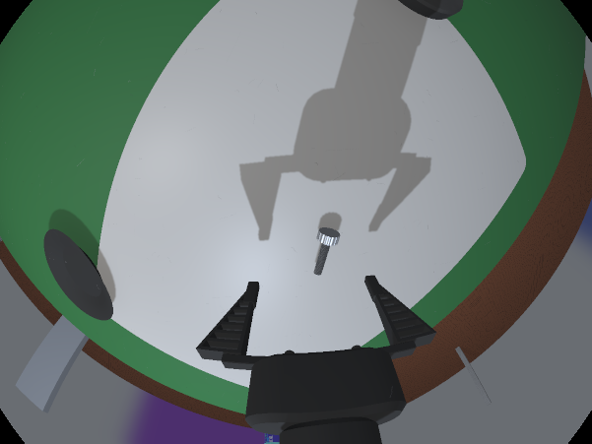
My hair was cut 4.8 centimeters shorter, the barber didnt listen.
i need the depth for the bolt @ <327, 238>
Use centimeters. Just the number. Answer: 17.6
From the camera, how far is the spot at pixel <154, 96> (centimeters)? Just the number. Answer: 13.6
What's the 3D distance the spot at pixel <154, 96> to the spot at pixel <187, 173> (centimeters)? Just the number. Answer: 7.8
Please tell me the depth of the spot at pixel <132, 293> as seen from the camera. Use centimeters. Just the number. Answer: 21.9
